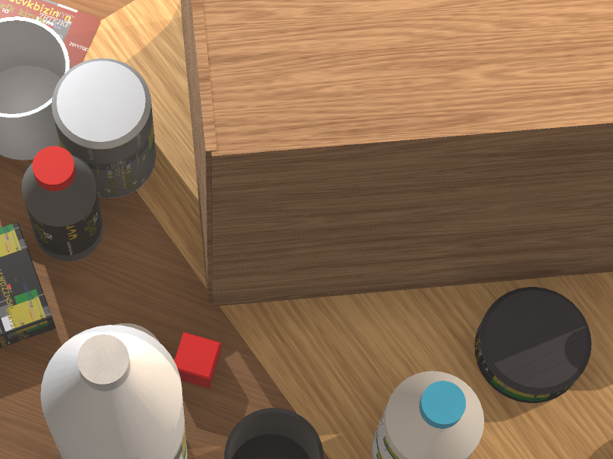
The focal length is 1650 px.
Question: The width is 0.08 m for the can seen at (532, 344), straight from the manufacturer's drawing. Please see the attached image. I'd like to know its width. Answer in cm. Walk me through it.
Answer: True span ≈ 8.0 cm (as stated)
There's nothing to calculate: the width is 8.0 cm.
